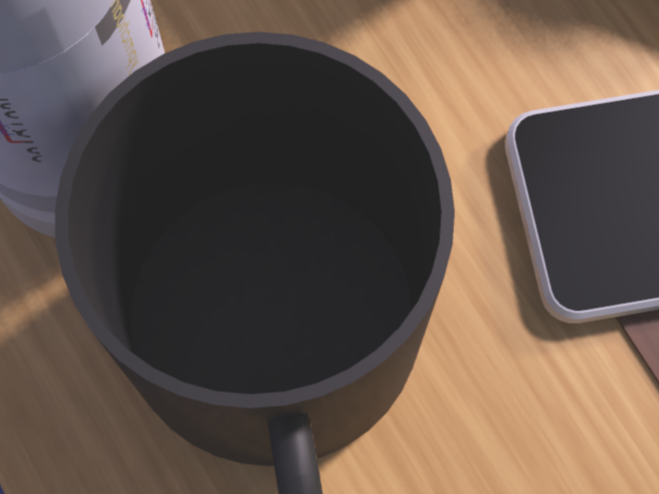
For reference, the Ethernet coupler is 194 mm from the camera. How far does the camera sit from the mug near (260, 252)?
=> ~348 mm
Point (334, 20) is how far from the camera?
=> ~378 mm
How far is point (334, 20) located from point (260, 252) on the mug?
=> ~85 mm
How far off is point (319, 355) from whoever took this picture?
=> ~338 mm
